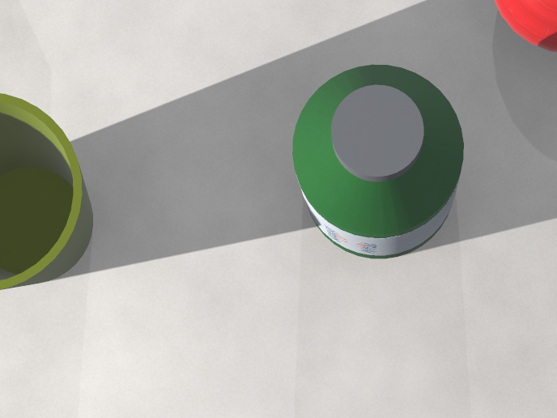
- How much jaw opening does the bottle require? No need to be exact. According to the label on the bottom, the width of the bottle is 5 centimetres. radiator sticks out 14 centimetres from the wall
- 5 centimetres
